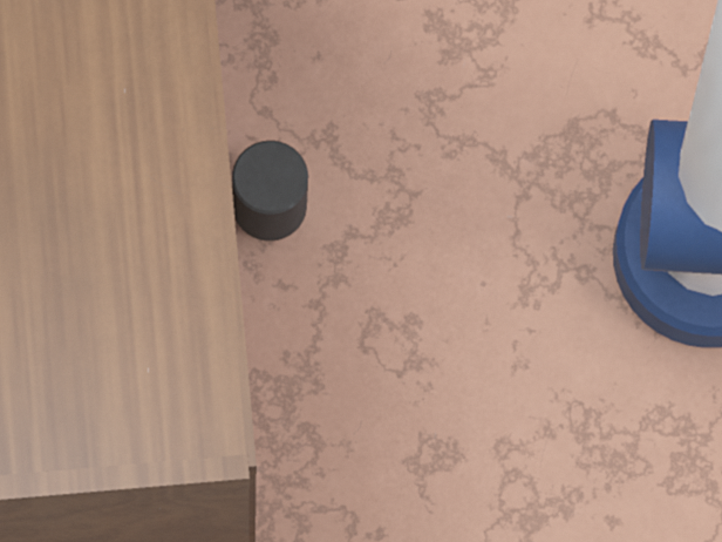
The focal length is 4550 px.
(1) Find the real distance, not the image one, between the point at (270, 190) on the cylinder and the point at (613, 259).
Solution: 0.19 m.
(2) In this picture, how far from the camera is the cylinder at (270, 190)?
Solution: 2.42 m.
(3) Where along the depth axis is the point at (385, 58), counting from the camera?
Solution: 2.5 m.
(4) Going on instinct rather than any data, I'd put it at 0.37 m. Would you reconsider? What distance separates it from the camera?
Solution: 2.5 m.
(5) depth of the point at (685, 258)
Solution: 2.34 m.
